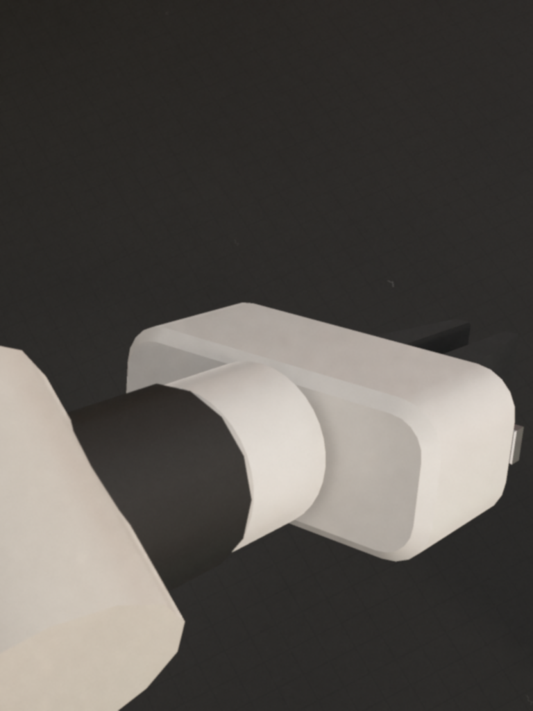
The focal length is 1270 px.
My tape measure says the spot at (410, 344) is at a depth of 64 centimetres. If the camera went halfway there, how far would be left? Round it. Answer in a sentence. That would be 32 centimetres.
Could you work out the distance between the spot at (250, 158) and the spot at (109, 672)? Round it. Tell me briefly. Straight line: 63 centimetres.
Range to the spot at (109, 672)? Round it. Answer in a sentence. It's 39 centimetres away.
